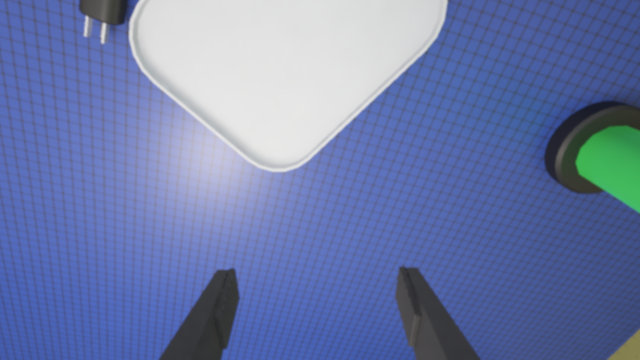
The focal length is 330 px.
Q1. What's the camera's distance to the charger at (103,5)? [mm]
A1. 238 mm

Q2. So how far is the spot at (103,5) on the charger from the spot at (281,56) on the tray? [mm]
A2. 134 mm

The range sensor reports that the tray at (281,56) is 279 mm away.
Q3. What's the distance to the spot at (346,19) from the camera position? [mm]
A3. 267 mm

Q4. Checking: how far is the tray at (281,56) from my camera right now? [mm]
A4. 279 mm

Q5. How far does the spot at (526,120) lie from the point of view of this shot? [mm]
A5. 315 mm

